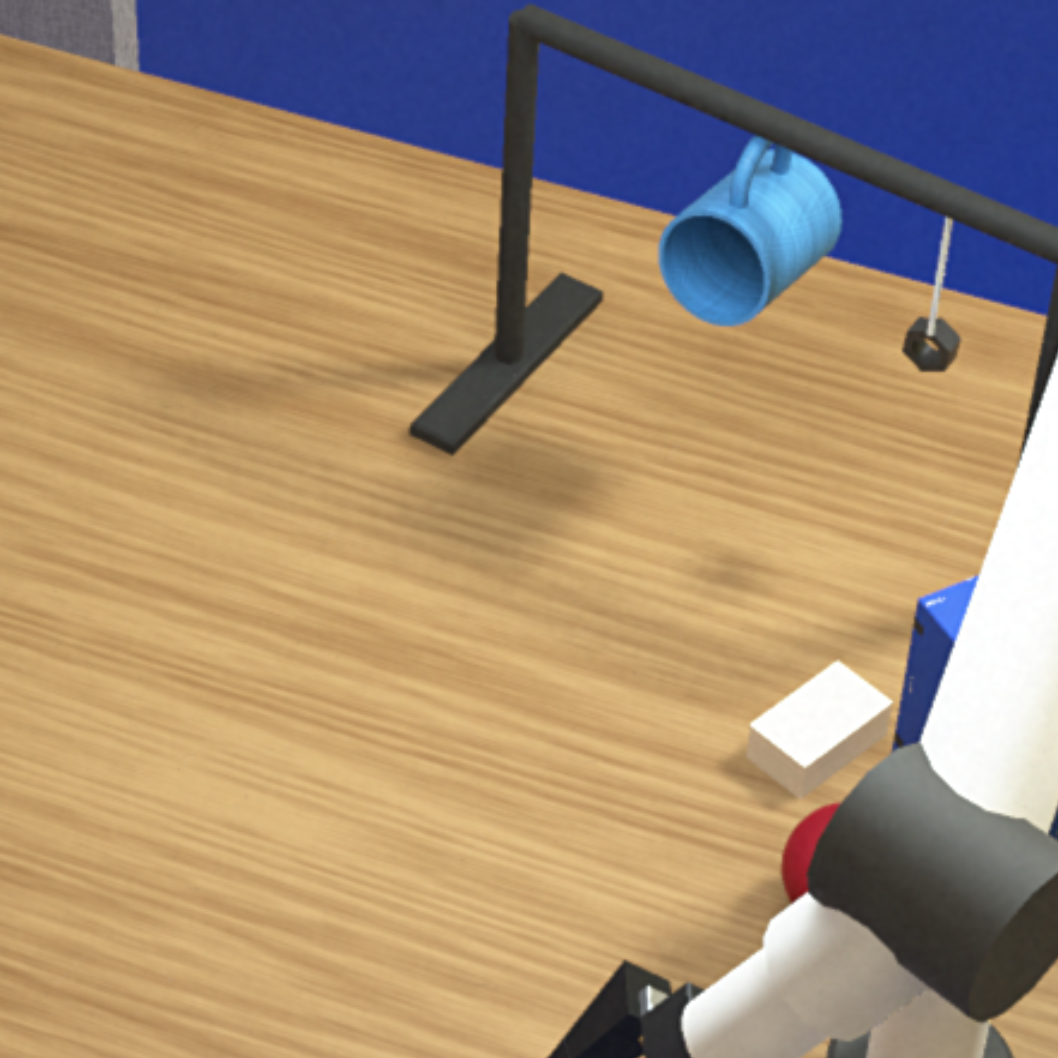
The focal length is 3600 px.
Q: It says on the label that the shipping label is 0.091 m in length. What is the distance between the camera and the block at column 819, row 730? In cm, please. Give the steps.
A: Real span: about 7.3 cm
Edges: (763, 770), (873, 688)
Span in the image = sqrt((873 - 763)^2 + (770 - 688)^2) = 137 px
Distance from the camera = focal length * real span / span in the image = 3600 * 7.3 / 137 = 191.8 cm
